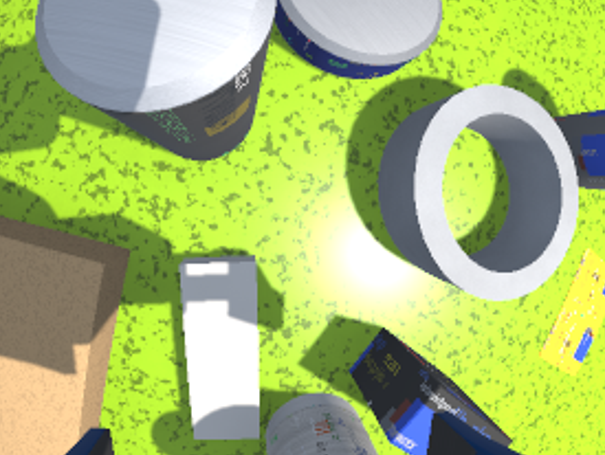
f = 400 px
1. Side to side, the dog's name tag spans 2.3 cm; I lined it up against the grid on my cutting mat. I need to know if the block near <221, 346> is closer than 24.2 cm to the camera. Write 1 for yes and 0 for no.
1
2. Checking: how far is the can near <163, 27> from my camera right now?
Approx. 7 cm.
